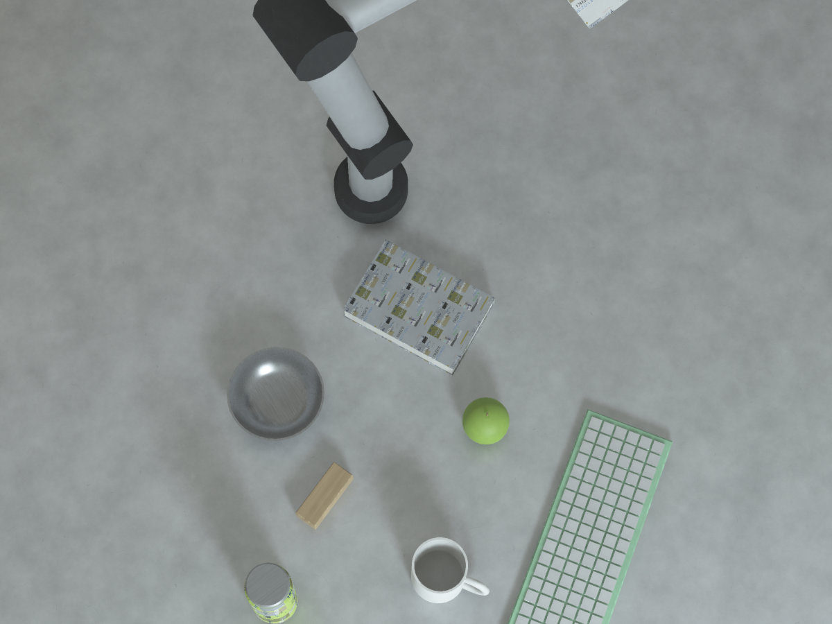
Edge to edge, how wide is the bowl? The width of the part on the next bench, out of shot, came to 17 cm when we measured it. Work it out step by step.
Depth ≈ 228.5 cm
Edge pixels: (232, 415), (318, 372)
Apparent size = √((318 − 232)² + (415 − 372)²) = 96 px
Focal length ≈ 1600 px
Physical size = depth × apparent size / focal length = 228.5 × 96 / 1600 = 13.7 cm
